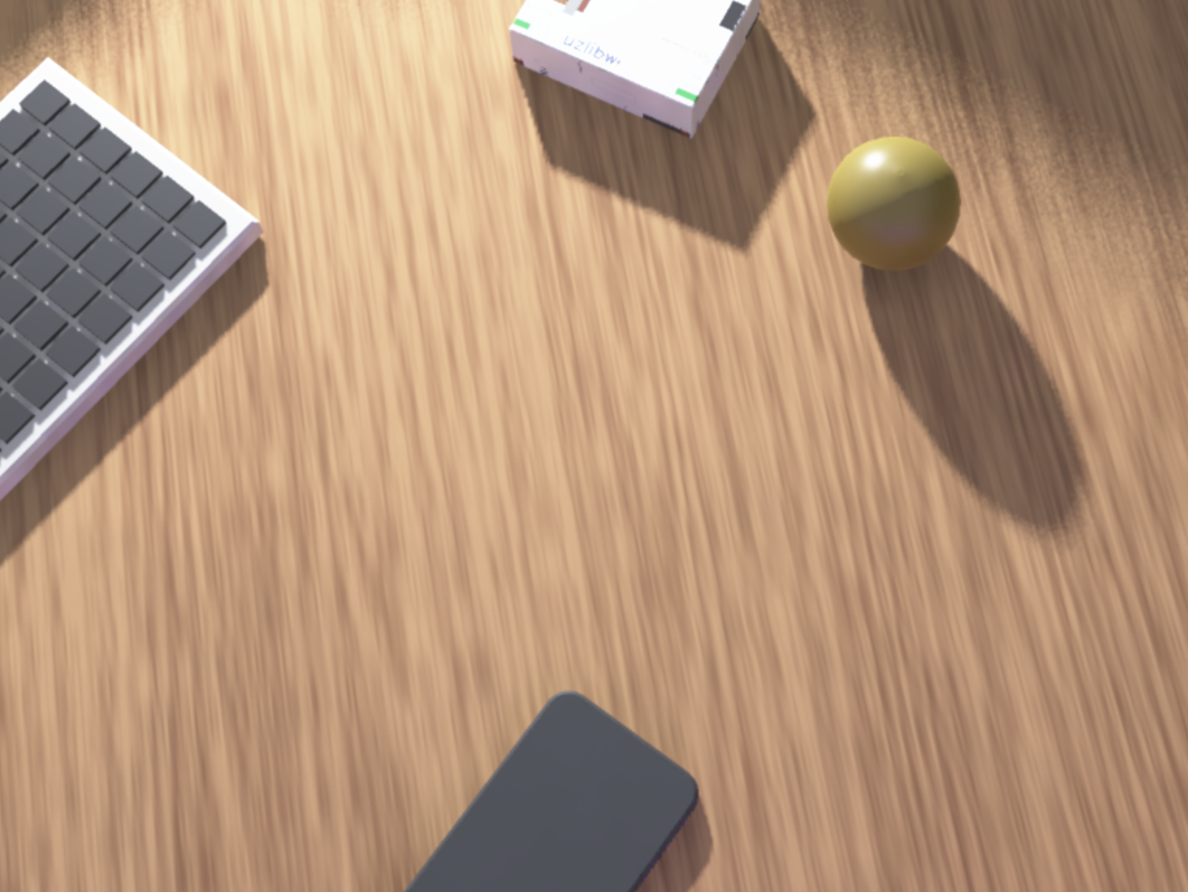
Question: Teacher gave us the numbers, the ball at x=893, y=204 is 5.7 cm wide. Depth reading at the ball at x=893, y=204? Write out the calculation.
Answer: True span = 5.7 cm (from the question)
Opposite edges: (826, 203), (960, 203)
Span in pixels = 960 - 826 = 134 px
Focal length ~ 1950 px
Depth = focal length * true span / span in pixels = 1950 * 5.7 / 134 = 82.9 cm
